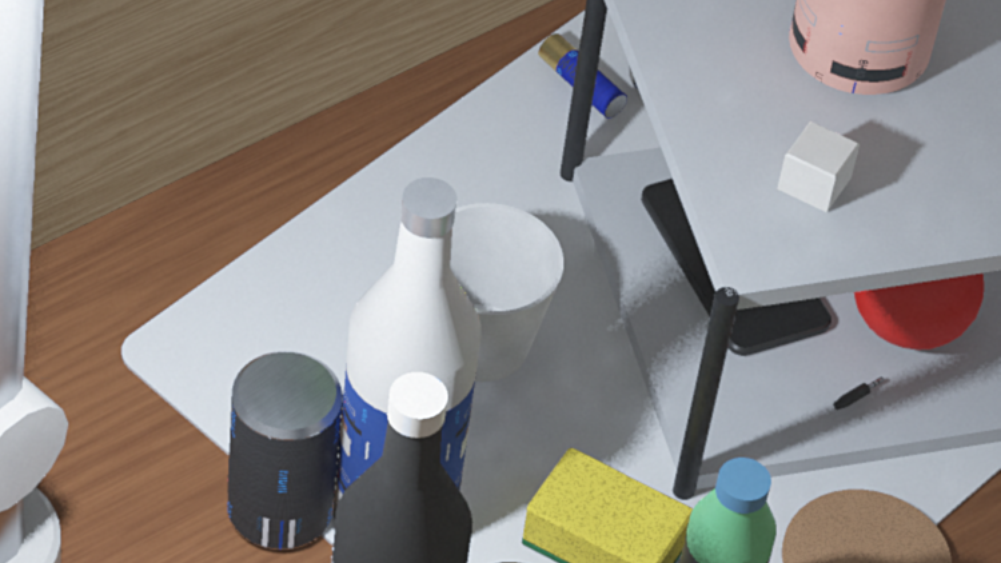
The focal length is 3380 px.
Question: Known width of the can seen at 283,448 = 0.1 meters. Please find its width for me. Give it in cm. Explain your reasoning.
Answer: Real size = 10.0 cm (your figure)
Answer: 10.0 cm
